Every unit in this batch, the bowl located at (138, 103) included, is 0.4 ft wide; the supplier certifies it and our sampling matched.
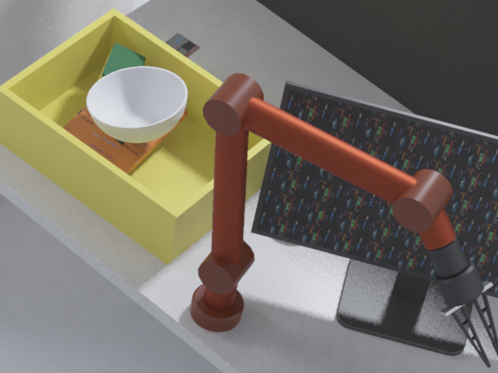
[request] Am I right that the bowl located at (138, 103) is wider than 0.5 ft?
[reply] No
